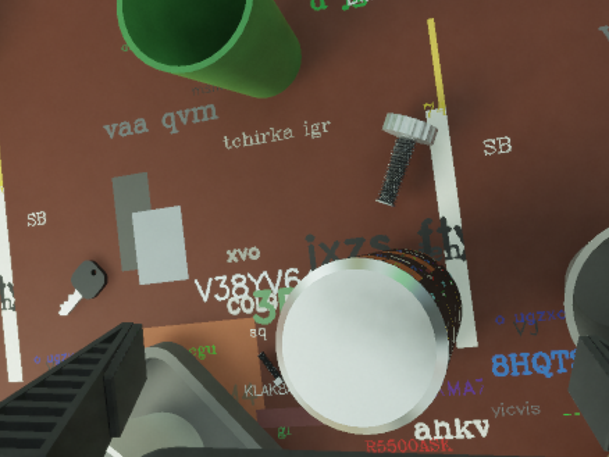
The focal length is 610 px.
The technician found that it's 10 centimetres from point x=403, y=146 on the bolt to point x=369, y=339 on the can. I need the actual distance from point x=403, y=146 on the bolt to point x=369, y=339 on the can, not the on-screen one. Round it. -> 10 centimetres
